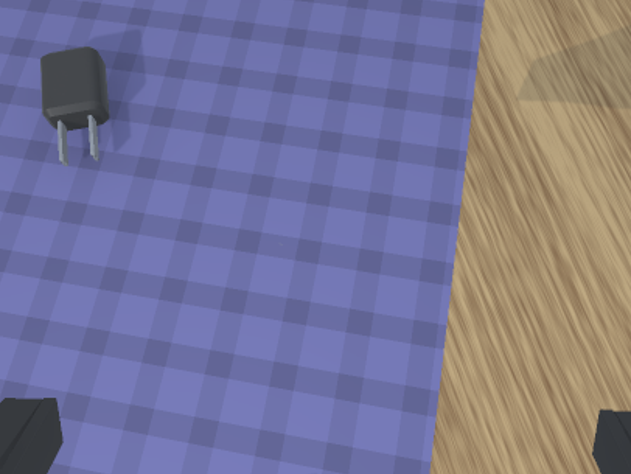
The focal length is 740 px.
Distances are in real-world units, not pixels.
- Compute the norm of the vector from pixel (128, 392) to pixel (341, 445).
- 8 centimetres
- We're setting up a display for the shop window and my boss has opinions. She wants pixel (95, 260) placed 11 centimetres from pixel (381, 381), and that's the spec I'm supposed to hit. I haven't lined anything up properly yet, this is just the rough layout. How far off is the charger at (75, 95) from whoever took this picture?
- 29.6 centimetres
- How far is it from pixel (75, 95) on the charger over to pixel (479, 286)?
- 17.8 centimetres
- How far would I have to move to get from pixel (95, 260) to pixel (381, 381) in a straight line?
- 12.1 centimetres
